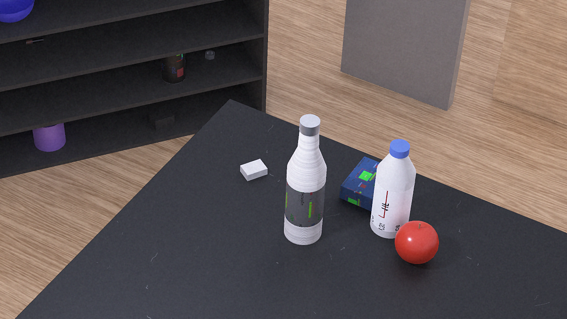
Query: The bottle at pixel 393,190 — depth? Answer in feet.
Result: The depth is 5.6 ft.
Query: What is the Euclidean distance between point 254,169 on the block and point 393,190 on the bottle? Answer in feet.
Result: roughly 0.9 ft
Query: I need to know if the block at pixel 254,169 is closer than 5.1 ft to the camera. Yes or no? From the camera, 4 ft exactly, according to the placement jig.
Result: Yes
